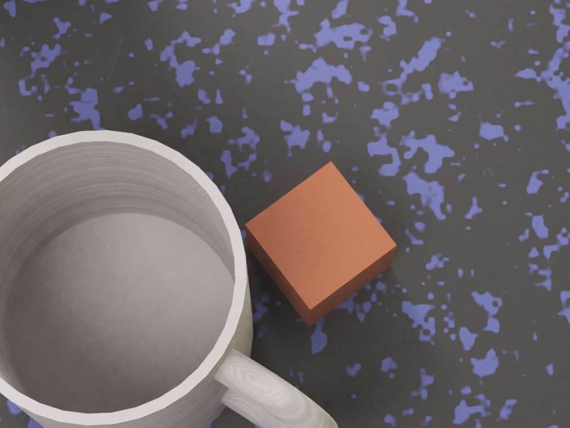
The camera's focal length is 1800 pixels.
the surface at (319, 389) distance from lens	22 inches
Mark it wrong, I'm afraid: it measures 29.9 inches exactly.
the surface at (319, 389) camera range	29.9 inches
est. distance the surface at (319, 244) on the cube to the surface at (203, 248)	2.5 inches
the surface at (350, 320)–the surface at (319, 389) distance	1.3 inches
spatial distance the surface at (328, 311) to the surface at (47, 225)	4.9 inches
